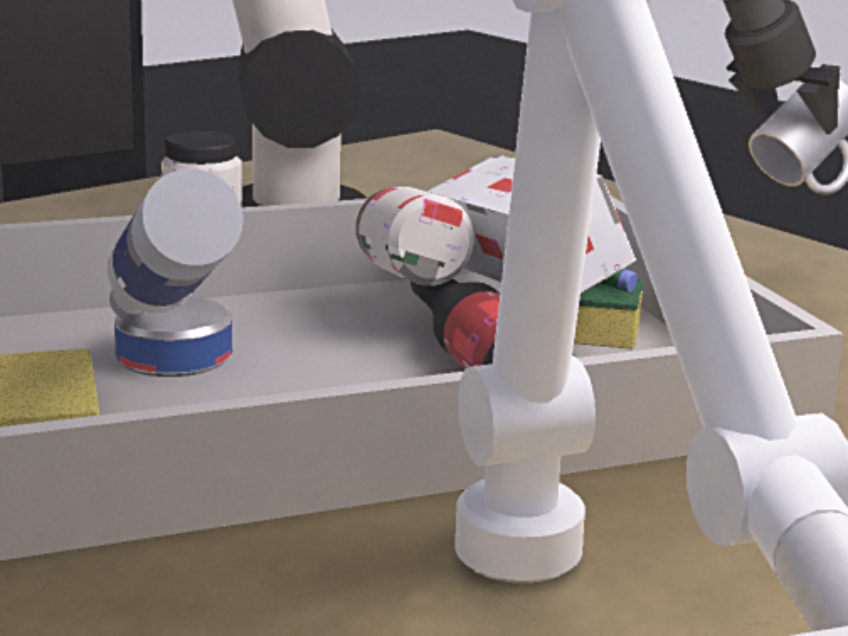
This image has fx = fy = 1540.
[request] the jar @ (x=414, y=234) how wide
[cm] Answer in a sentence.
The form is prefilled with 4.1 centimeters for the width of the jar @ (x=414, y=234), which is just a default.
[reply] It's about 6.6 cm across.
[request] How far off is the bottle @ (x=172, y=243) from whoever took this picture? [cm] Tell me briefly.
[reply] Around 91.5 cm.
